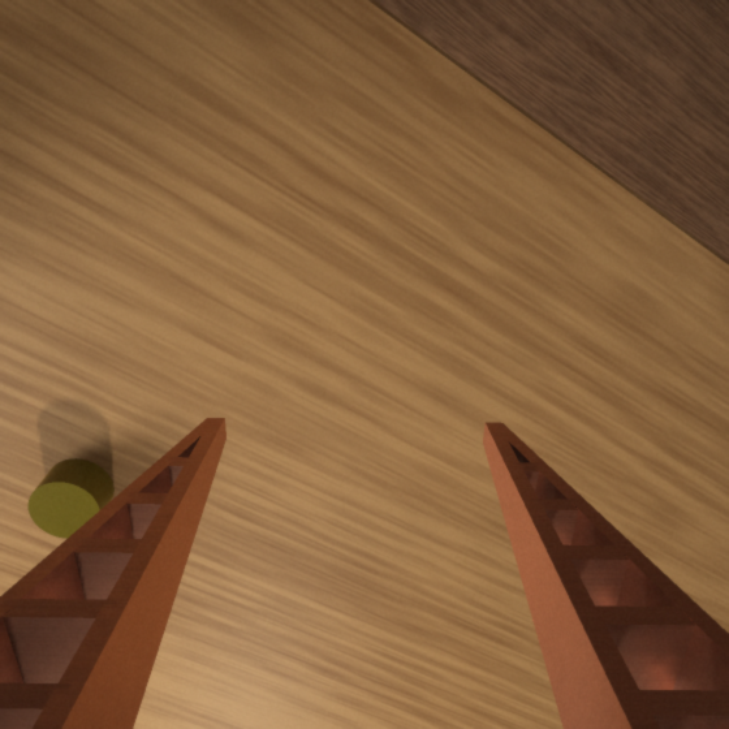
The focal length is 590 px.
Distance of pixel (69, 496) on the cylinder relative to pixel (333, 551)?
17.7 centimeters

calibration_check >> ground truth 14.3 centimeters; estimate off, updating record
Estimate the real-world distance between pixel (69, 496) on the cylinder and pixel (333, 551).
14.3 centimeters

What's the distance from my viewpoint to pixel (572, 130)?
97.3 centimeters

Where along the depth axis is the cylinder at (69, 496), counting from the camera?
29.1 centimeters

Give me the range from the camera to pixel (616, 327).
29.2 centimeters

